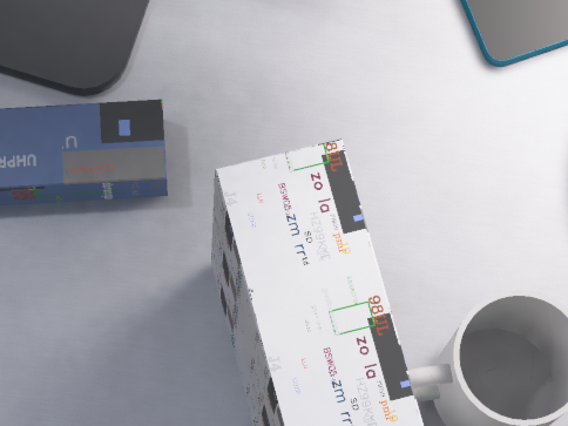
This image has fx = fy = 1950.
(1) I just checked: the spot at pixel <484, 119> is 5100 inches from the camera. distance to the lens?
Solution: It looks closer to 44.4 inches, so I'd double-check that 5100 inches.
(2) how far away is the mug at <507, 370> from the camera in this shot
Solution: The camera is 42.9 inches from the mug at <507, 370>.
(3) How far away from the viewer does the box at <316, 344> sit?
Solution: Its depth is about 35 inches.
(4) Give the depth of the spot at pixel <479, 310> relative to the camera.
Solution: Depth: 39.5 inches.
